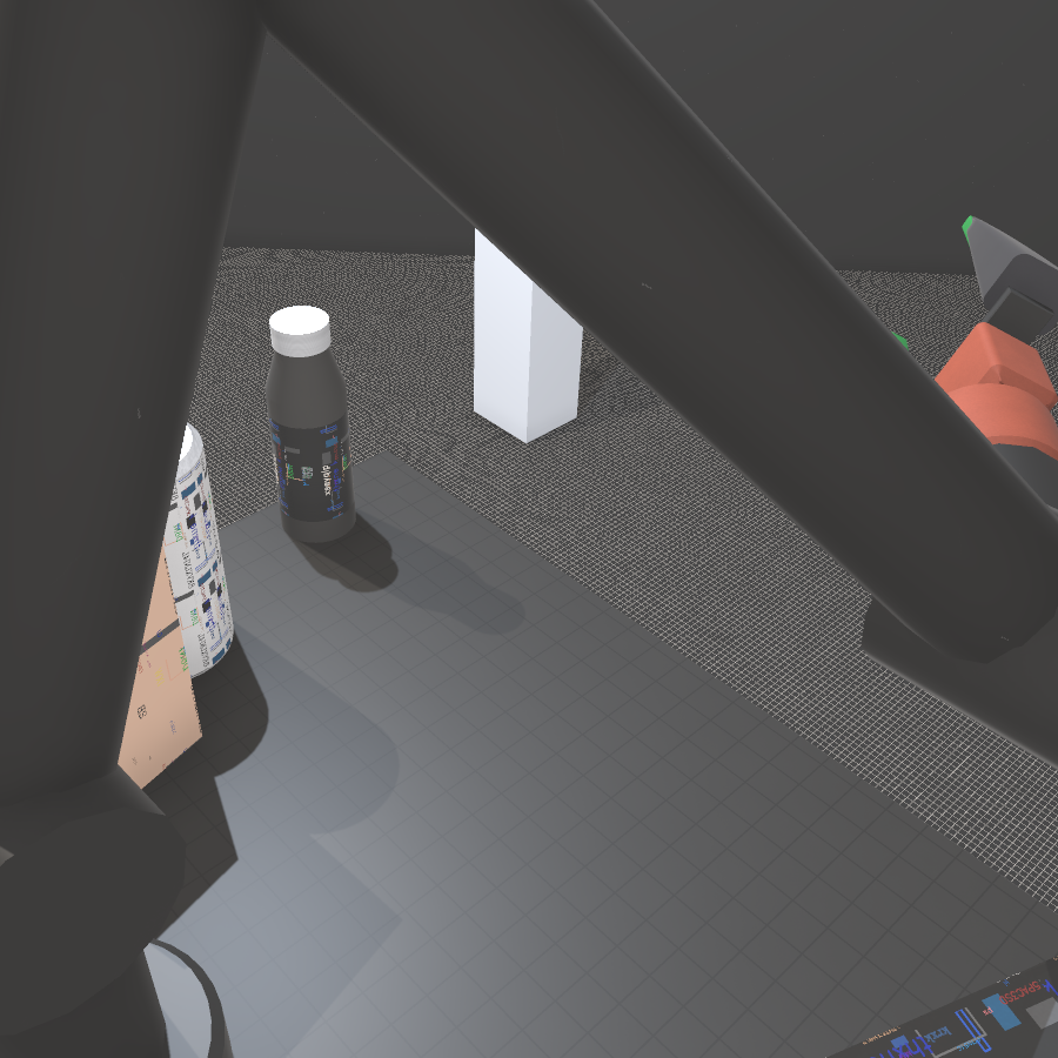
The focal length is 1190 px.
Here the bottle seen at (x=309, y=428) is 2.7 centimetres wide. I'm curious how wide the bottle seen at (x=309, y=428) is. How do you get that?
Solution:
Physical span ≈ 2.7 cm (from the question)
No estimate is needed, so the answer is 2.7 cm.
